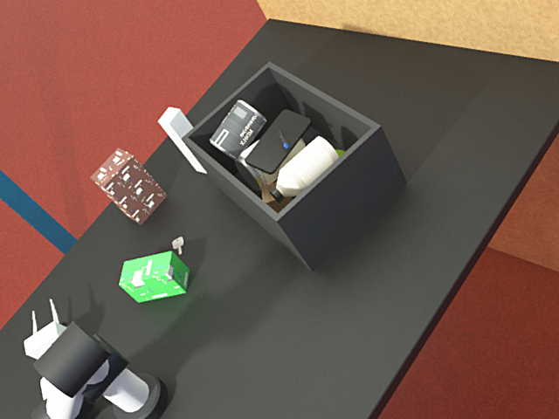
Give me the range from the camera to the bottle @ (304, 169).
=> 1.34 meters
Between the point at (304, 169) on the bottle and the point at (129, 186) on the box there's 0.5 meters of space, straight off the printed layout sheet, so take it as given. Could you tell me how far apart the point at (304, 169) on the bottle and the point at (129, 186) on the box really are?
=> 0.5 meters
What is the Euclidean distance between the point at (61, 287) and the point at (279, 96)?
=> 0.72 meters
